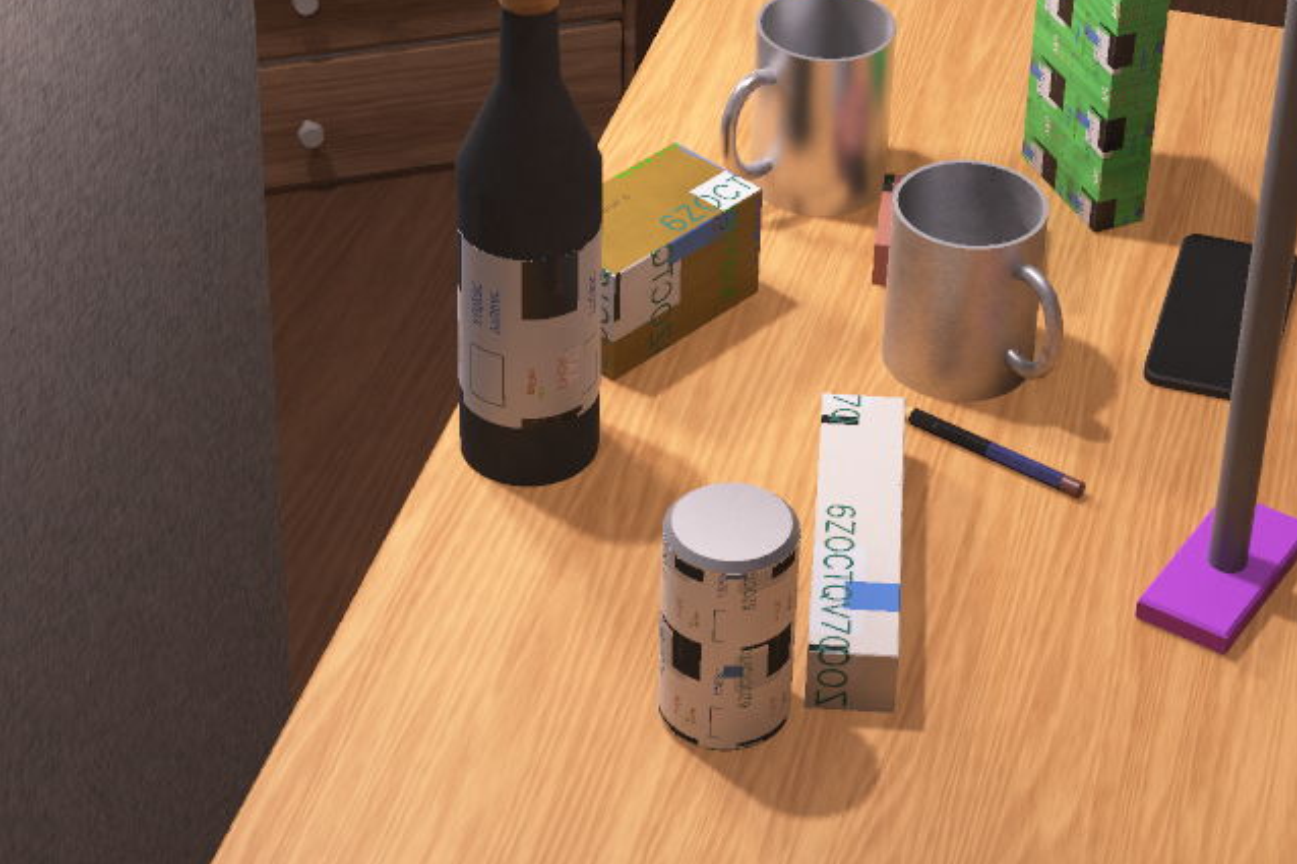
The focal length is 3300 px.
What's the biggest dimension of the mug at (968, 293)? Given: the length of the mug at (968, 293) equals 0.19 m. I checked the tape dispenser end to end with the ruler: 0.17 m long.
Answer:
0.19 m
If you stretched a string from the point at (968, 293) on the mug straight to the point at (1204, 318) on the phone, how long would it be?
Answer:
0.25 m
